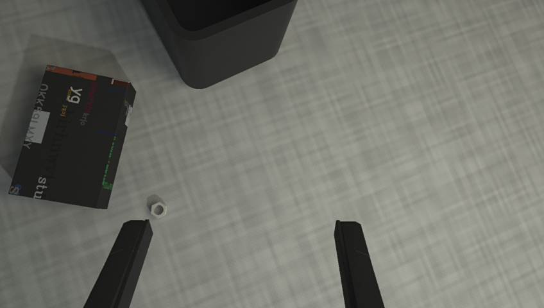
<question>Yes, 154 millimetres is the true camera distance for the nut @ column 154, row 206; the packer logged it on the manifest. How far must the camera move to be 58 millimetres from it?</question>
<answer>96 millimetres</answer>
